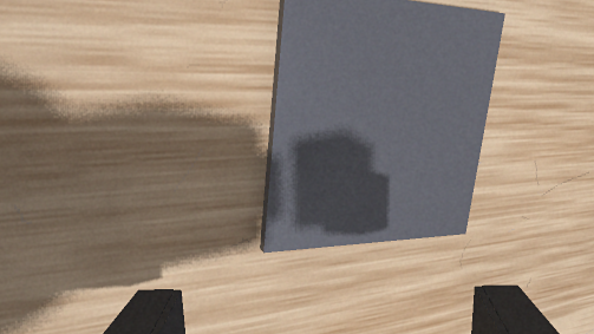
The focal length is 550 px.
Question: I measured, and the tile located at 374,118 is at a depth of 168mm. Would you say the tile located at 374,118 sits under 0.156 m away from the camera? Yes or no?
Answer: No.

